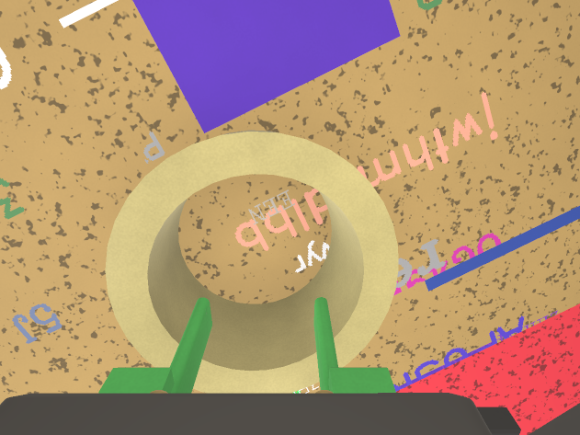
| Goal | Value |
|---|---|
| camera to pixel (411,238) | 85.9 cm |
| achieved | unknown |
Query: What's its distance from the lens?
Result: 16.8 cm
